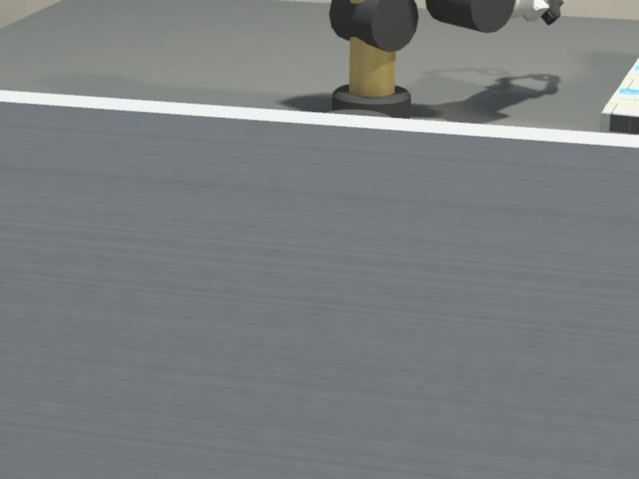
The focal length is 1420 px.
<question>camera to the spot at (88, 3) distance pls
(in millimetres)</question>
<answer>2392</answer>
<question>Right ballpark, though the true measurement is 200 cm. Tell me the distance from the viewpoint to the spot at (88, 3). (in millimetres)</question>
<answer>2000</answer>
